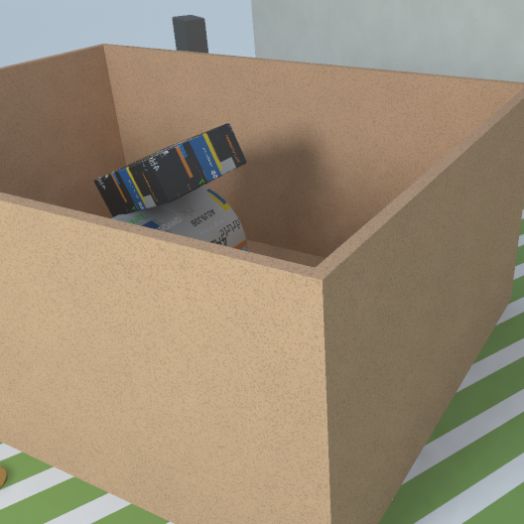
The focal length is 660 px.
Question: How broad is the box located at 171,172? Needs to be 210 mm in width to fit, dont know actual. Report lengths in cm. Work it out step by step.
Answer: Depth ~ 42.5 cm
Endpoints: (160, 149), (181, 196)
Size in pixels = sqrt((181 - 160)**2 + (196 - 149)**2) = 51 px
True size = depth * size in pixels / focal length = 42.5 * 51 / 660 = 3.3 cm
